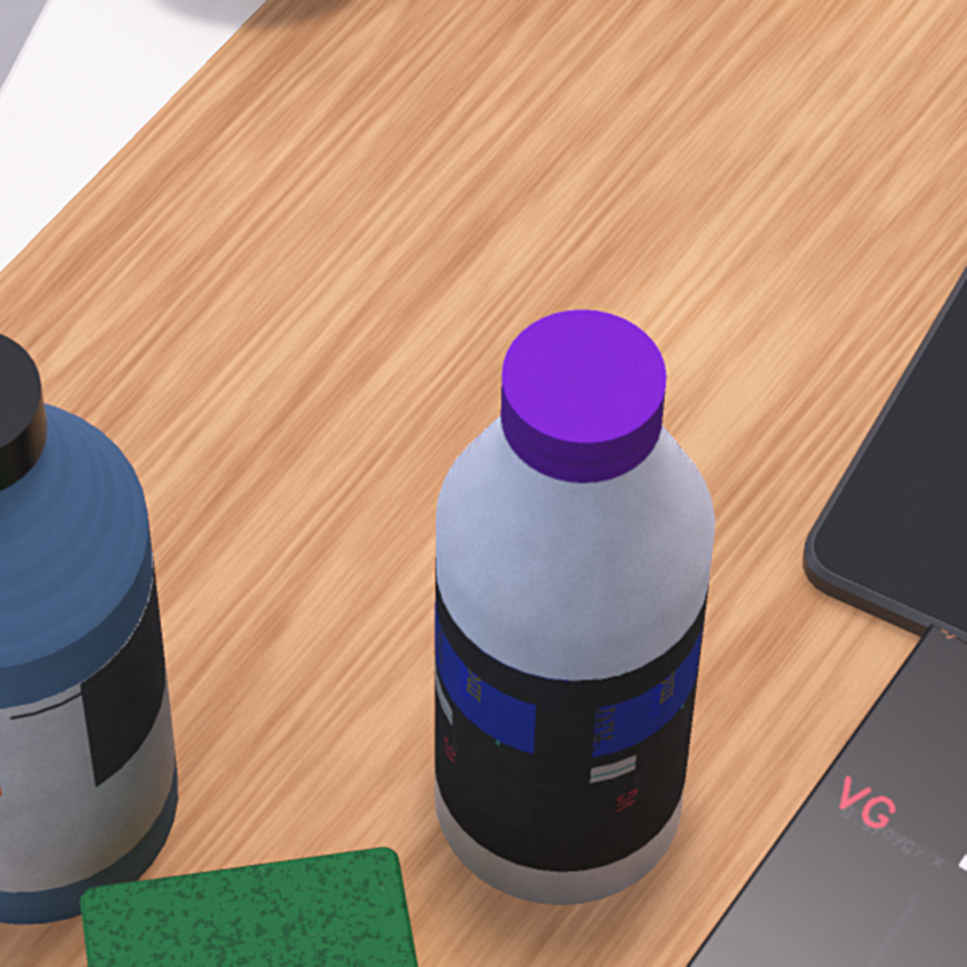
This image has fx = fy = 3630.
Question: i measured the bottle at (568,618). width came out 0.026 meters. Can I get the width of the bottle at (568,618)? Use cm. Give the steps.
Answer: Physical size: about 2.6 cm (from the question)
Answer: 2.6 cm
